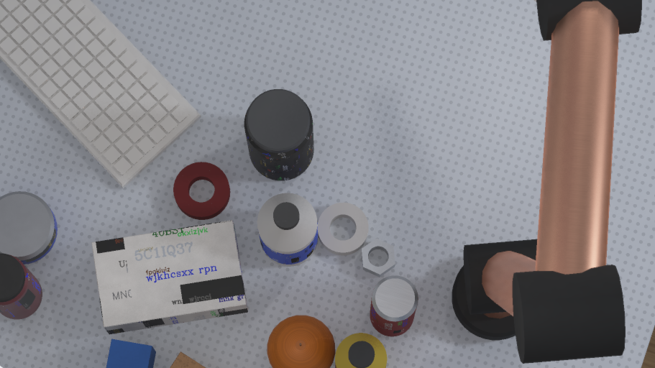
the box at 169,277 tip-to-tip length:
0.17 m
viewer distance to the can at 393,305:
2.25 m
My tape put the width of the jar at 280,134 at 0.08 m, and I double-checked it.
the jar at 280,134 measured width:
0.08 m
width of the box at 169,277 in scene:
0.11 m
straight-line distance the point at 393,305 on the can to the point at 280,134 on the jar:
0.24 m
